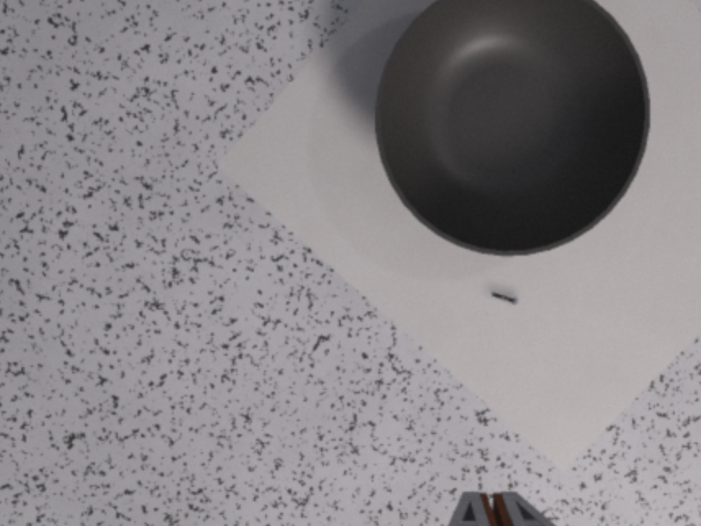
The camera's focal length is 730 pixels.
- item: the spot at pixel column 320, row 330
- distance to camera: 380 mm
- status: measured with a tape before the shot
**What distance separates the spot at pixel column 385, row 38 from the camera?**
That's 348 mm.

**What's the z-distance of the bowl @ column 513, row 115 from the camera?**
352 mm from the camera.

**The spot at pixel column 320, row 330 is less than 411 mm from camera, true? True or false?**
true

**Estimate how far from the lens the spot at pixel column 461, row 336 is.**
The depth is 380 mm.

